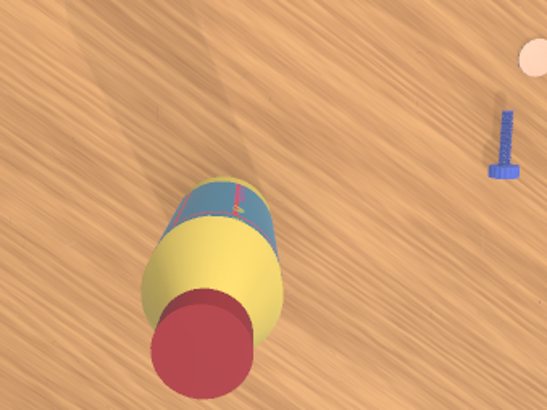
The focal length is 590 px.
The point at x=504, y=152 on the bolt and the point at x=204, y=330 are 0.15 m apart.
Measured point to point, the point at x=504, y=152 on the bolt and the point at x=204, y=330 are 0.15 m apart.
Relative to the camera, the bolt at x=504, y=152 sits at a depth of 0.23 m.
